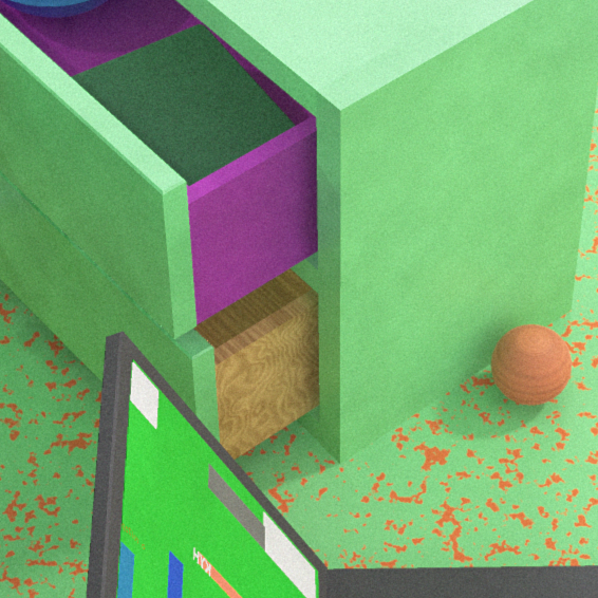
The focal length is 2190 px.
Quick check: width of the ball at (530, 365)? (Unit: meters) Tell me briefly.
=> 0.038 meters, roughly.
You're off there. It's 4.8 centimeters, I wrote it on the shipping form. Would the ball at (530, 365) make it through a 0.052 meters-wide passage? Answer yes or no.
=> Yes.
